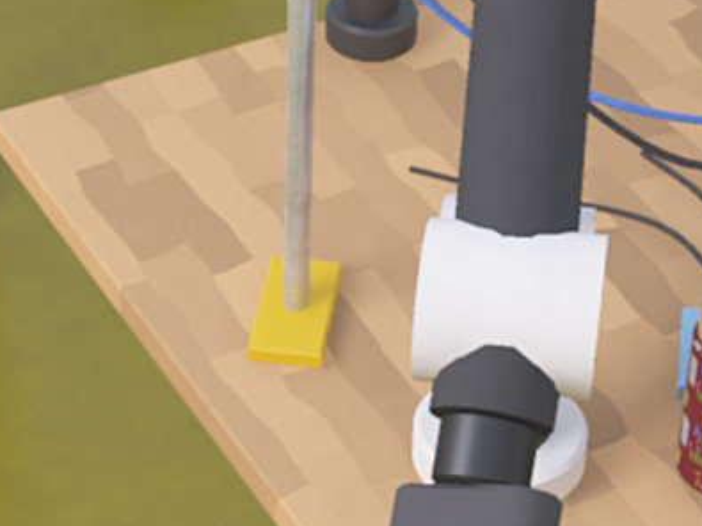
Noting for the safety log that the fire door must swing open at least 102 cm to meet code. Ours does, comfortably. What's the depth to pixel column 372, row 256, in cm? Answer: 234 cm
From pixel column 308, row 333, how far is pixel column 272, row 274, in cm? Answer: 8 cm
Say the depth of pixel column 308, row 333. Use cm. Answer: 224 cm
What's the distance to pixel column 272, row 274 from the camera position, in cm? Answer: 229 cm
